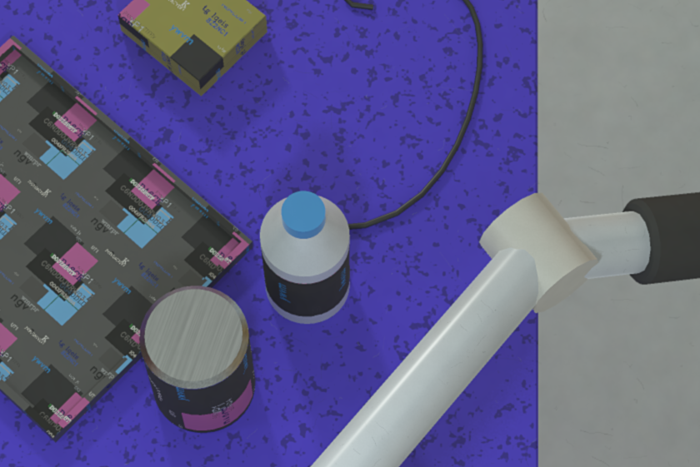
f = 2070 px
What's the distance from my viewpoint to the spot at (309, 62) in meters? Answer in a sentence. The camera is 1.6 m from the spot at (309, 62).
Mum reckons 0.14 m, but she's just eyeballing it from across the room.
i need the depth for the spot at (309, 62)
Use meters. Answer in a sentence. It's 1.6 m away.
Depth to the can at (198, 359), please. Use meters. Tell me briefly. Looks like 1.39 m.
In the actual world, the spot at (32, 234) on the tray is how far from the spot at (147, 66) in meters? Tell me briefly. Around 0.16 m, point to point.
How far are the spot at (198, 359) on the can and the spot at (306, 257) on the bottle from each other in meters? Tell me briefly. Roughly 0.1 m in a straight line.
